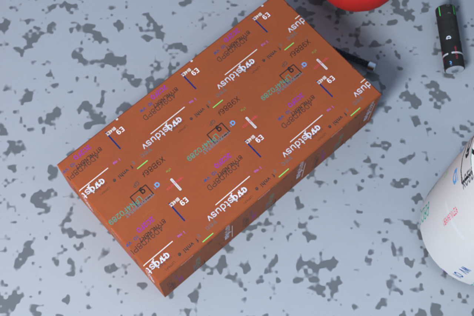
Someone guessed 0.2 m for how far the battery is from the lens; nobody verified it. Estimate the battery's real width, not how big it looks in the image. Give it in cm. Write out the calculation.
Depth ≈ 57.5 cm
Opposite edges: (440, 40), (459, 37)
Size in pixels = √((459 - 440)² + (40 - 37)²) = 19 px
Focal length ≈ 800 px
Actual size = depth × size in pixels / focal length = 57.5 × 19 / 800 = 1.4 cm
